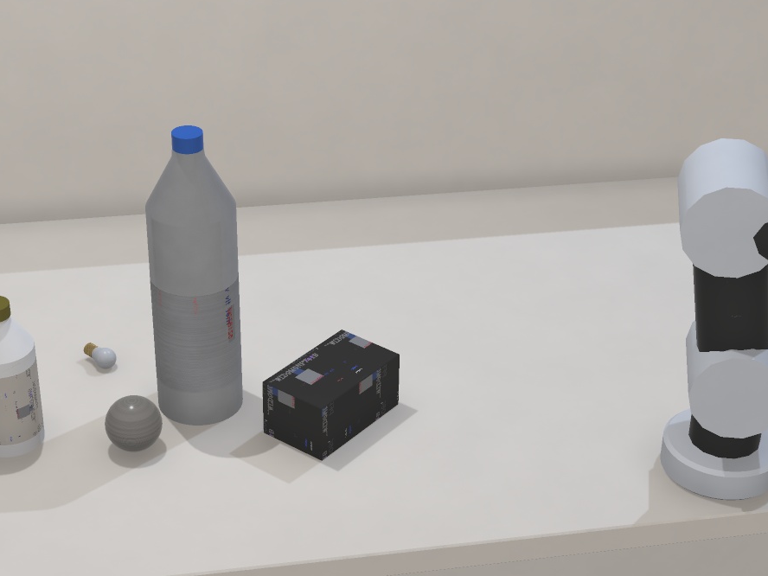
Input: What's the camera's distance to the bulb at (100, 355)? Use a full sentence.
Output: The distance from the camera to the bulb at (100, 355) is 1.78 metres.
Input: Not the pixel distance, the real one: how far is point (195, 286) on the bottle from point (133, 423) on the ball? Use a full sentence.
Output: The vector from point (195, 286) on the bottle to point (133, 423) on the ball has a length of 0.15 metres.
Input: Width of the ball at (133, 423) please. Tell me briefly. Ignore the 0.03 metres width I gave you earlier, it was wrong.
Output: Edge to edge, the ball at (133, 423) spans 0.05 metres.
